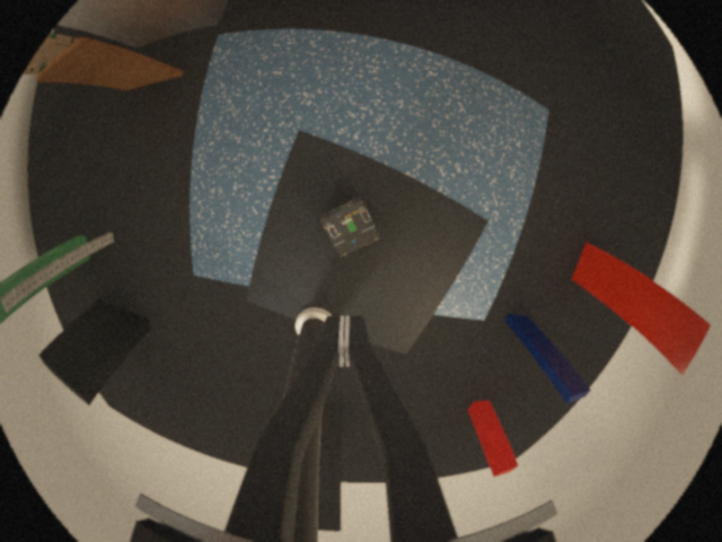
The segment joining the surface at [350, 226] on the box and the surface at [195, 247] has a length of 0.36 m.
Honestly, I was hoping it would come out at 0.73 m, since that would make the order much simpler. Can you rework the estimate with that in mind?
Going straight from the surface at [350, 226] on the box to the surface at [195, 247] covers 0.36 m.
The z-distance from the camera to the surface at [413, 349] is 1.72 m.
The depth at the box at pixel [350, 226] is 0.4 m.
